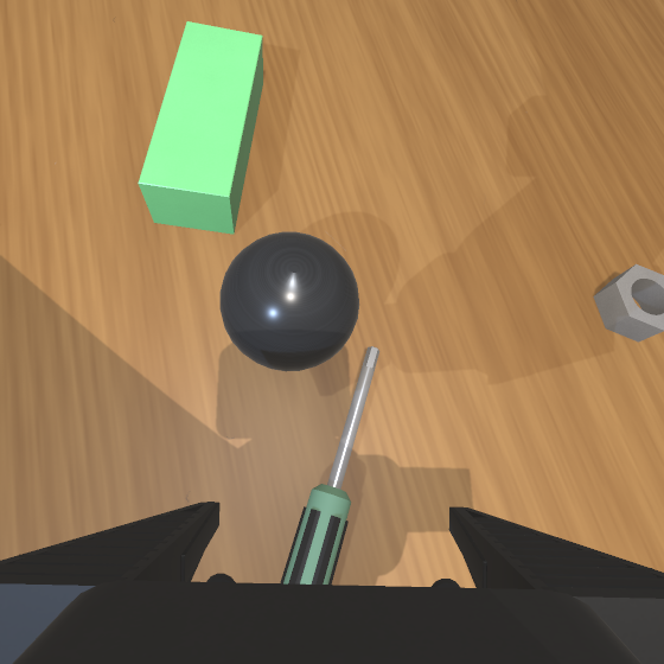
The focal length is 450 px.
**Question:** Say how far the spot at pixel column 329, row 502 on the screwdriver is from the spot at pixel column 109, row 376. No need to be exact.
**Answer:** 0.11 m

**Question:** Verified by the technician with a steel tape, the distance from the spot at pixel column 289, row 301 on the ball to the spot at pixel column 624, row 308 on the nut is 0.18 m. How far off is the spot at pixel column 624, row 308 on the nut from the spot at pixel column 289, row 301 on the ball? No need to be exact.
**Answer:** 0.18 m

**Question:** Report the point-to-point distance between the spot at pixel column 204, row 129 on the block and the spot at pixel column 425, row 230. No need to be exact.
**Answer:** 0.13 m

